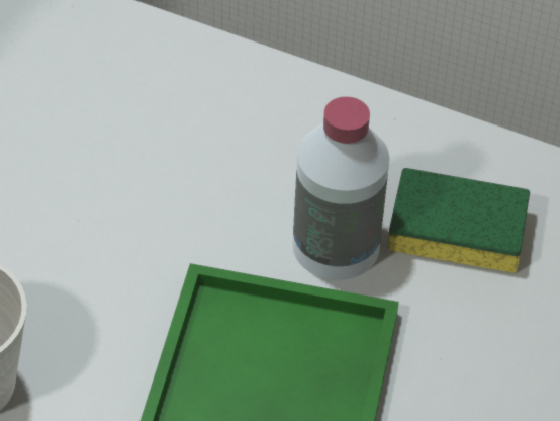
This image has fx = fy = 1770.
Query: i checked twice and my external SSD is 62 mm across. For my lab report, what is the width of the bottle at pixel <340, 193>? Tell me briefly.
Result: About 60 mm across.
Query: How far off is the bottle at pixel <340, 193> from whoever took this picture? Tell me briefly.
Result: Looks like 1164 mm.
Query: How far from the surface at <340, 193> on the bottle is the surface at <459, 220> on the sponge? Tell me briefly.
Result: Around 116 mm.
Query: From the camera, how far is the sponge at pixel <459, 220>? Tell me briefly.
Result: 1240 mm, roughly.
